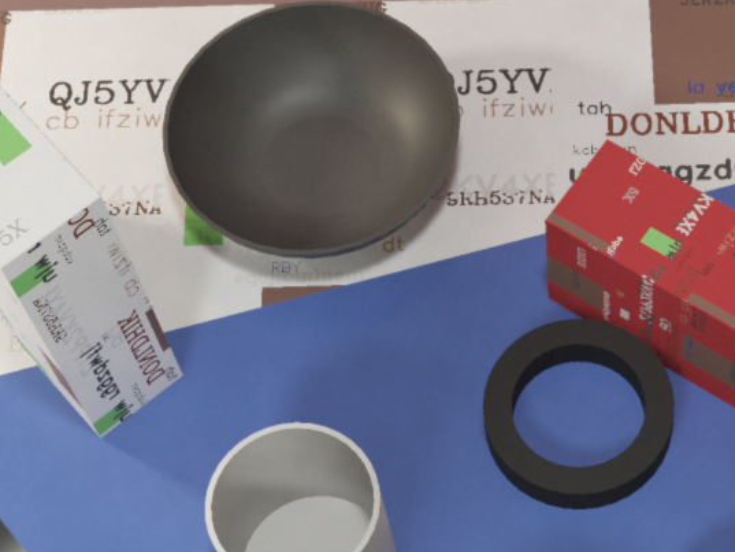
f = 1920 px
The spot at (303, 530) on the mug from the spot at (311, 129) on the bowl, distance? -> 26.4 cm
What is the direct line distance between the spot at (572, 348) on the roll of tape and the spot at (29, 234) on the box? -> 32.4 cm
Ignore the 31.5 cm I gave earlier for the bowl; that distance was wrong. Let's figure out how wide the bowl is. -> 17.5 cm
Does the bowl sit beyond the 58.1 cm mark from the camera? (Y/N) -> Y
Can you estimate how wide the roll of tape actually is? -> 10.6 cm
